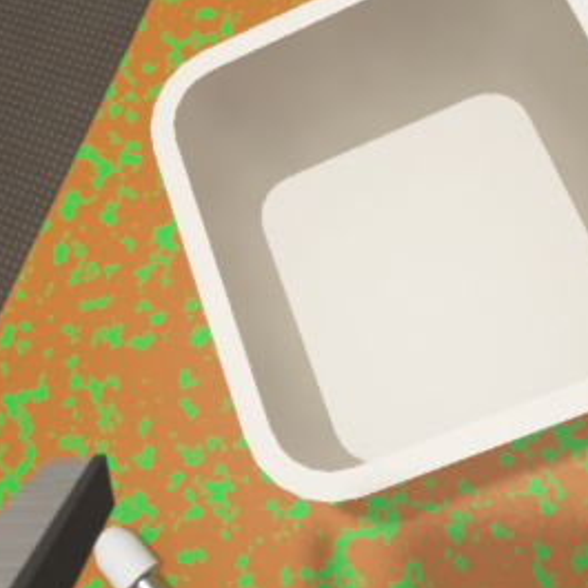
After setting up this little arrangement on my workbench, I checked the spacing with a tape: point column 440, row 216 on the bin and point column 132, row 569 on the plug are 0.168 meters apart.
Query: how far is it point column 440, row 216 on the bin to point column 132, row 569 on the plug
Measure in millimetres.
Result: 168 millimeters
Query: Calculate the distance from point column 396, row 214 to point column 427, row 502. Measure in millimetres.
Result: 106 millimeters
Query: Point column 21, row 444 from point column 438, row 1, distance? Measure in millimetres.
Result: 227 millimeters
